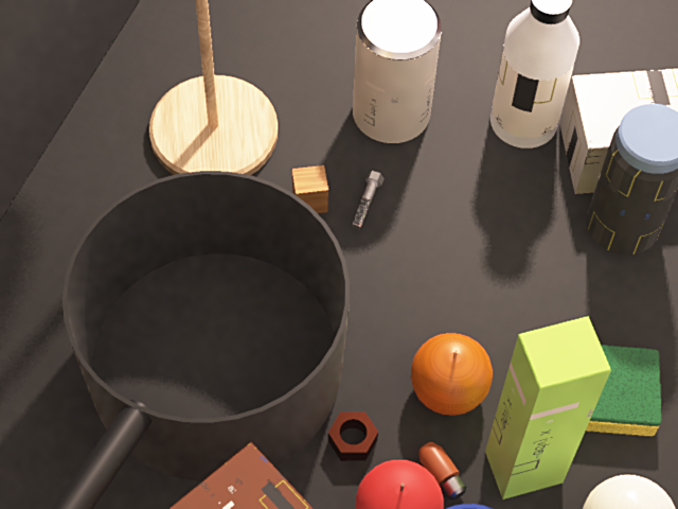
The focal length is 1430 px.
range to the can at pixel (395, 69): 110.8 cm
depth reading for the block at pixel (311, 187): 113.8 cm
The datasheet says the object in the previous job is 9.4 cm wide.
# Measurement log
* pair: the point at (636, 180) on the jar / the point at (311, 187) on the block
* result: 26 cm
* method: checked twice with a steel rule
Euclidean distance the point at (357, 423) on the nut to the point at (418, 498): 9.9 cm
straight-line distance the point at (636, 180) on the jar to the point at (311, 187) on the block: 26 cm
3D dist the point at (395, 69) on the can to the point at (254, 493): 41.6 cm
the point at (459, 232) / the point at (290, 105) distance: 19.1 cm
